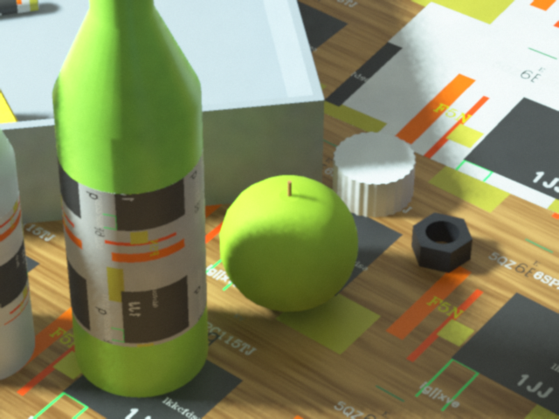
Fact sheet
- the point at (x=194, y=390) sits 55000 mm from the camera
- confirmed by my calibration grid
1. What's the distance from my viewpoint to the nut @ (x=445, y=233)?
1168 mm
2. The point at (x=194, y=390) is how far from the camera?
It looks closer to 1078 mm, so I'd double-check that 55000 mm.
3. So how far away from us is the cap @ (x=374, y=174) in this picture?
1178 mm
